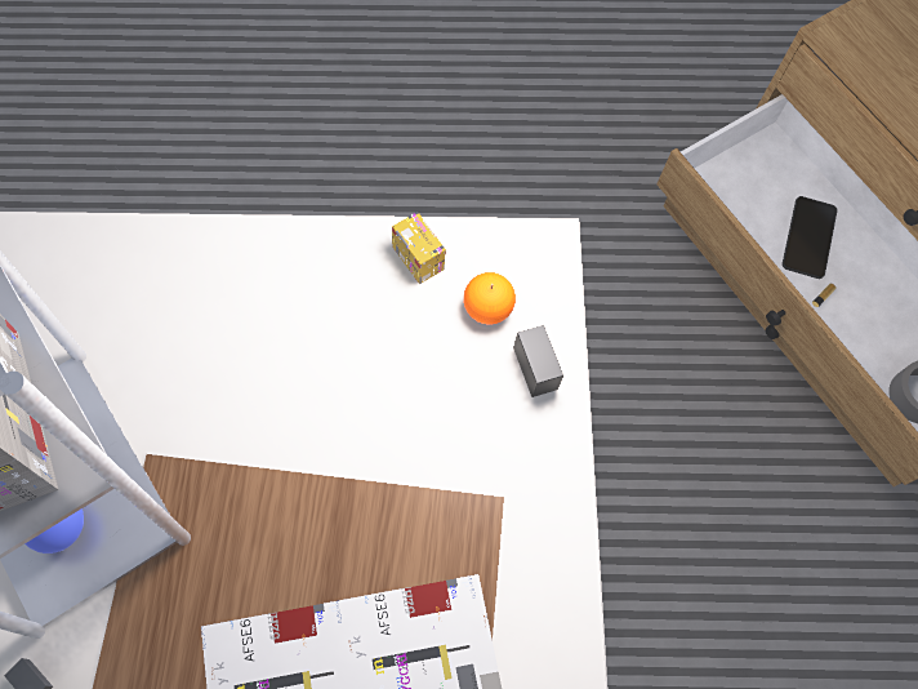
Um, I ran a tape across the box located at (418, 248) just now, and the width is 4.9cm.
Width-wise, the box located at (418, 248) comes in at 4.9cm.
